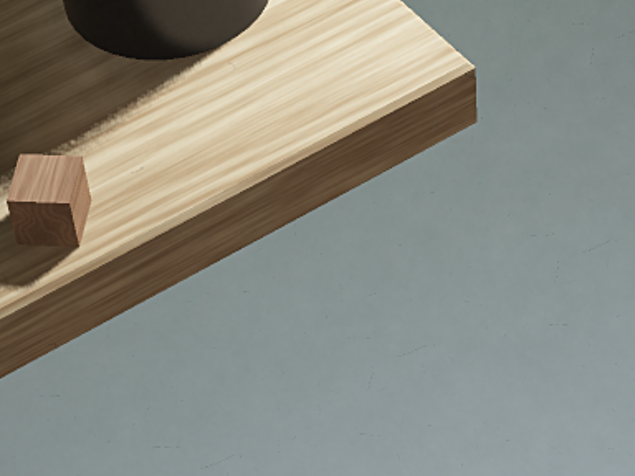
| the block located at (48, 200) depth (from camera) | 67 cm |
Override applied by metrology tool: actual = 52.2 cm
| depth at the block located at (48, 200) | 52.2 cm |
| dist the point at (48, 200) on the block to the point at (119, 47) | 6.9 cm |
